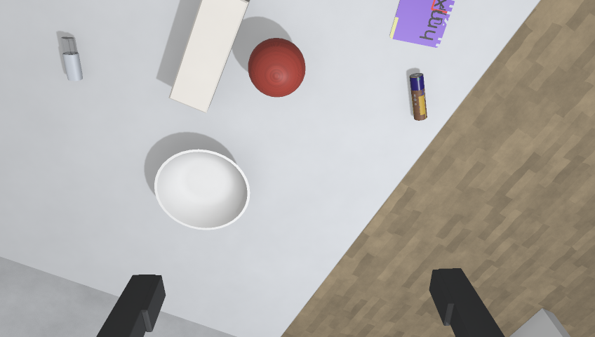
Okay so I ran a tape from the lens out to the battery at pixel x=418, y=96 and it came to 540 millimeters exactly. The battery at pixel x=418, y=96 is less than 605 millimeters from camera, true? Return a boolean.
True
